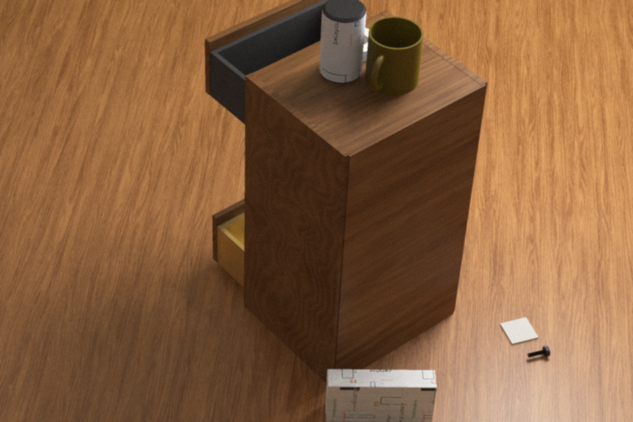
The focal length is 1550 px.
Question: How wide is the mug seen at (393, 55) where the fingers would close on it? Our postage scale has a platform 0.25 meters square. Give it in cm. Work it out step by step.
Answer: Distance ~ 234.5 cm
Edge pixels: (366, 53), (421, 57)
Size in the image = sqrt((421 - 366)**2 + (57 - 53)**2) = 55 px
Physical size = distance * size in the image / focal length = 234.5 * 55 / 1550 = 8.3 cm
